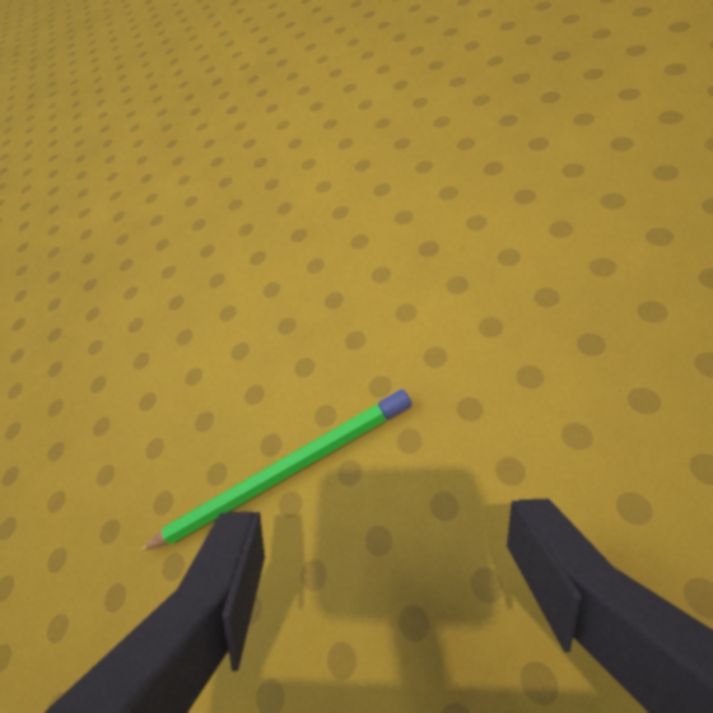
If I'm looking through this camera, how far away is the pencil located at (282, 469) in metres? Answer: 0.152 m
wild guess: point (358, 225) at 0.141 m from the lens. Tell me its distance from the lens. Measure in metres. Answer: 0.21 m
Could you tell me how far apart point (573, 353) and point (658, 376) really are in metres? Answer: 0.028 m
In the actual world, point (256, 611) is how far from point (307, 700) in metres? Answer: 0.031 m
